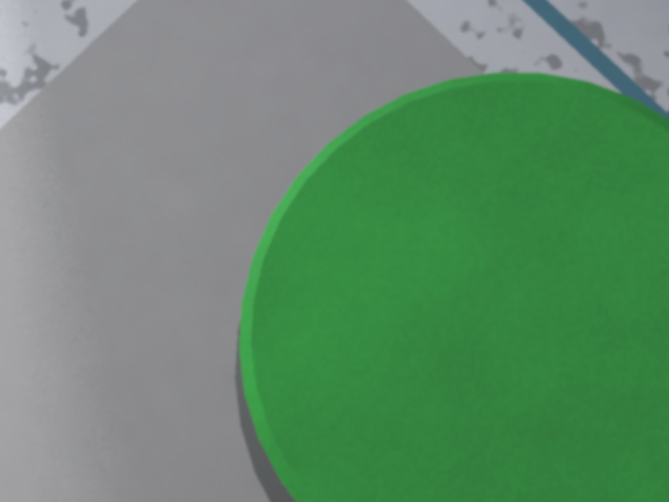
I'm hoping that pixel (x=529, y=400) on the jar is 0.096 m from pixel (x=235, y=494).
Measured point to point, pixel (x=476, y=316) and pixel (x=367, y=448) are 0.024 m apart.
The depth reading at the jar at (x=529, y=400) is 0.459 m.
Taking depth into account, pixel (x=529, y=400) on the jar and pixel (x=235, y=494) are 0.161 m apart.
